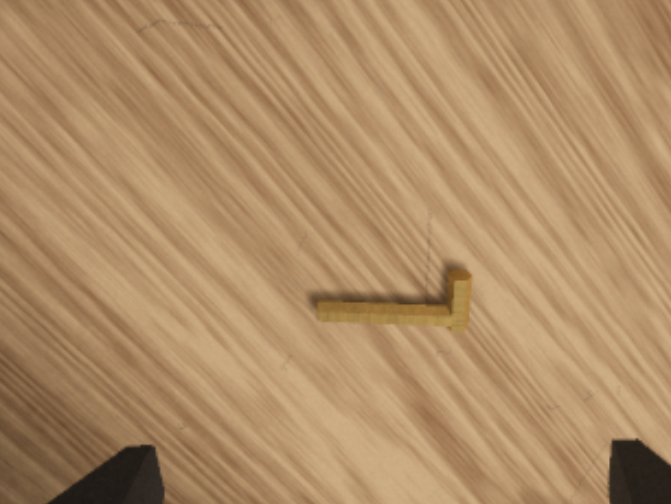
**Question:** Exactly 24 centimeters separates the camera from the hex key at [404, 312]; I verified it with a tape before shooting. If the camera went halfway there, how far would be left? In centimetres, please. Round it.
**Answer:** 12 centimeters

